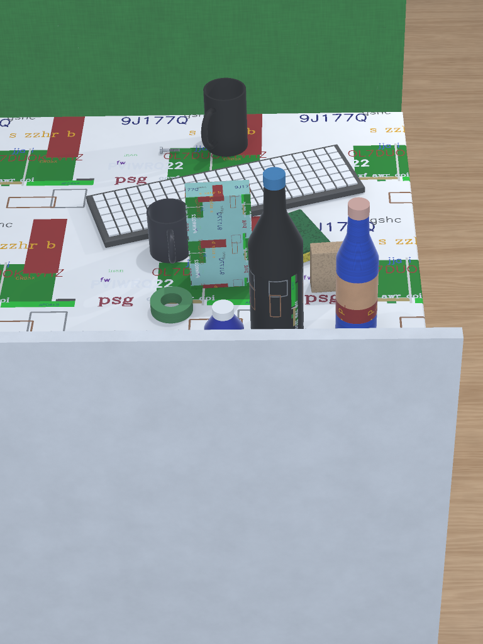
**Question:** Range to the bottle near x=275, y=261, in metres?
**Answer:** roughly 2.1 m

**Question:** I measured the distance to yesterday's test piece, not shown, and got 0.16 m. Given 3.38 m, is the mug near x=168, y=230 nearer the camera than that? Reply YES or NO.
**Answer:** YES

